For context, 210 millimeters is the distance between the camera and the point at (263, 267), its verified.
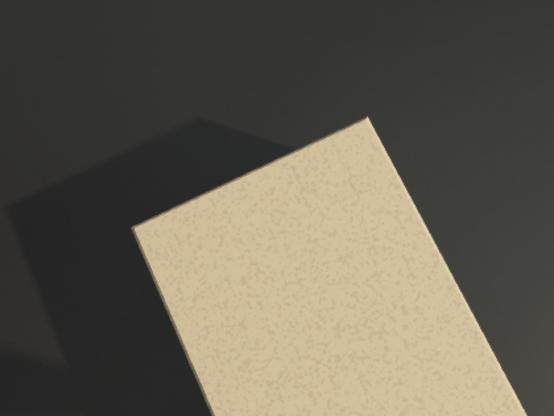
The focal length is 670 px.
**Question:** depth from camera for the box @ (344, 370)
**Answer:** roughly 199 millimeters

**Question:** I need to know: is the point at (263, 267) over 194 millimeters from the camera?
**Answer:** yes

